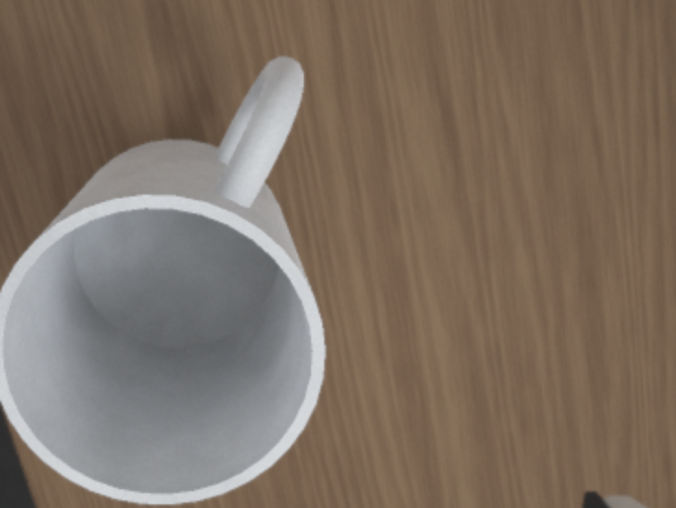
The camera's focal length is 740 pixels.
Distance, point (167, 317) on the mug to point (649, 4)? About 195 mm.
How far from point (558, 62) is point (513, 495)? About 169 mm.
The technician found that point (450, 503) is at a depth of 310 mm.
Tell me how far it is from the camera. 310 mm.
